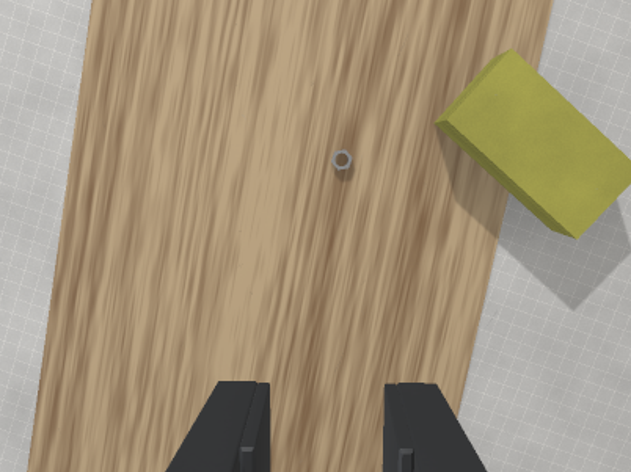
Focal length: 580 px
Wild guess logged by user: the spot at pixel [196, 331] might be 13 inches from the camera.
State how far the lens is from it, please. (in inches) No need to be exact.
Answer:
12 inches
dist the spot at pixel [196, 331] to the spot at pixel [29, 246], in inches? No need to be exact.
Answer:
4 inches
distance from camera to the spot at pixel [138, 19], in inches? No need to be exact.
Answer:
11 inches
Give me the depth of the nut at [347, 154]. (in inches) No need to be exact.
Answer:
12 inches
